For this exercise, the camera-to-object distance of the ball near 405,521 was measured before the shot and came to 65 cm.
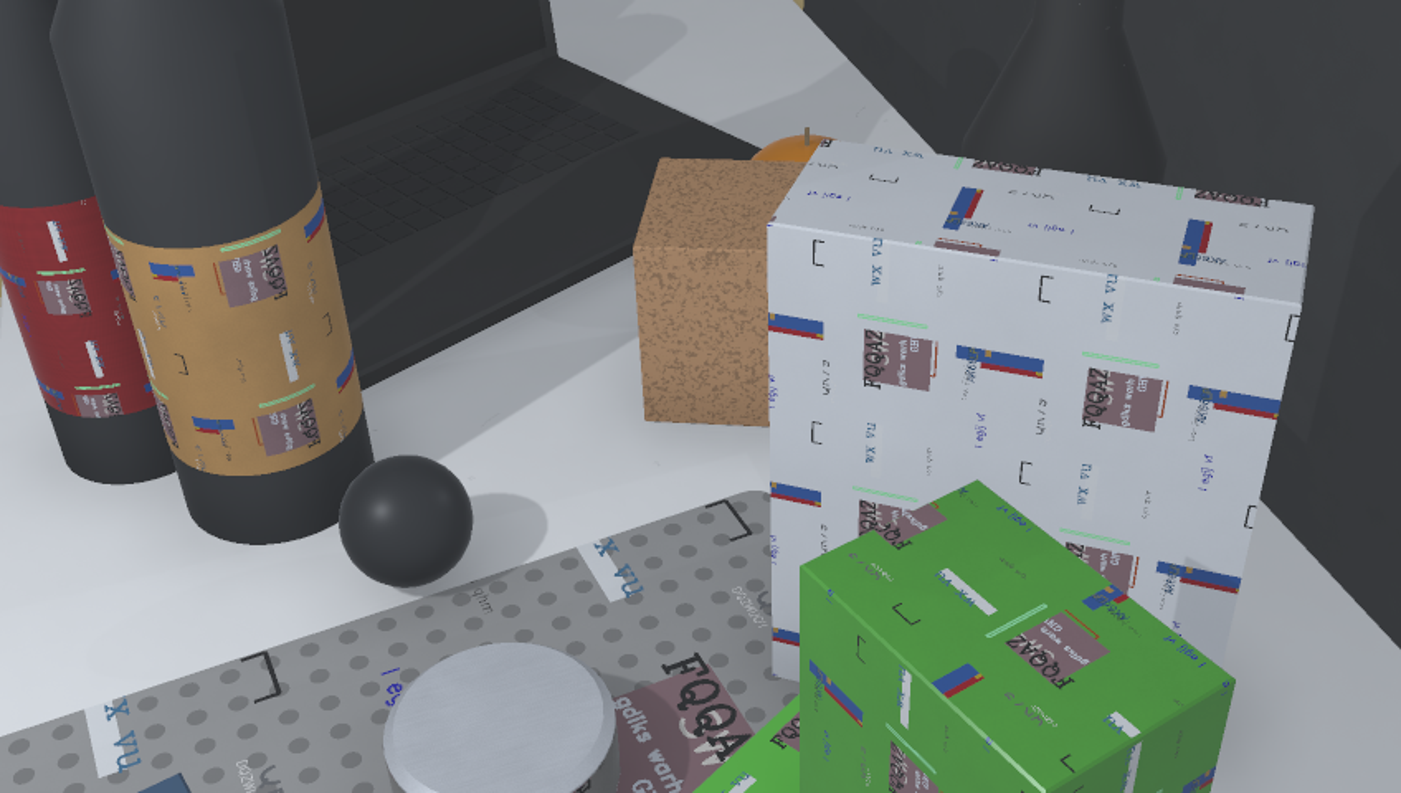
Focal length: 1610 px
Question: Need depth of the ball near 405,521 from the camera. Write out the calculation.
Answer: Depth ≈ 65.0 cm (your figure)
There's nothing to calculate: the depth is 65.0 cm.
